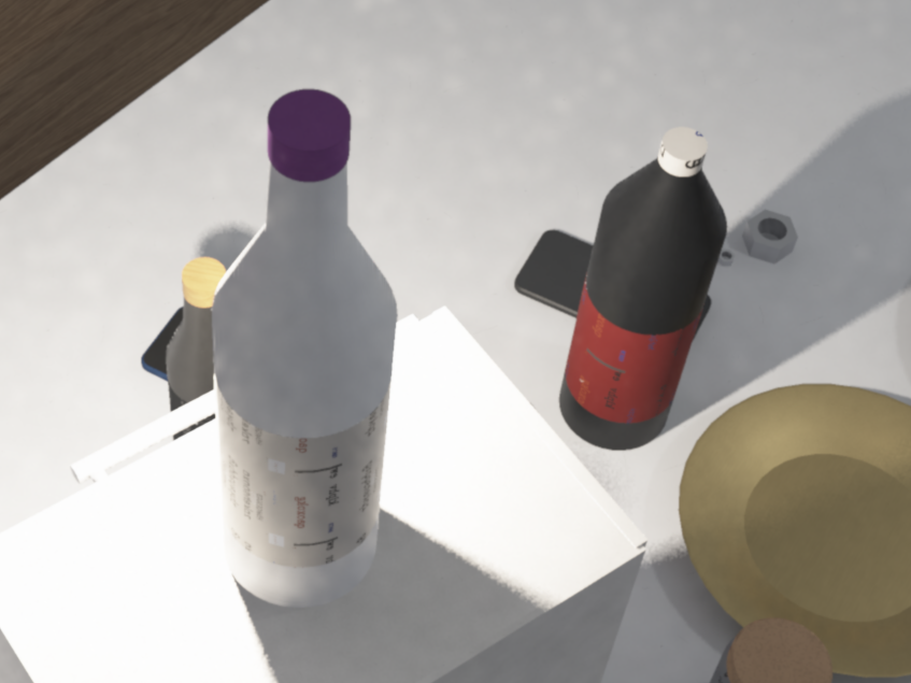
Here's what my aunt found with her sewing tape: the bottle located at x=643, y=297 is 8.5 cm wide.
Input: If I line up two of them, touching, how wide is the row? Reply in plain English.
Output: That comes to 17 cm.
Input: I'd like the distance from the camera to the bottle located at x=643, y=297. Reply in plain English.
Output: That's 126.3 cm.
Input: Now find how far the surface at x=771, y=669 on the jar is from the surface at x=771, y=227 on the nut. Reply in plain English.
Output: It comes to 47.9 cm.
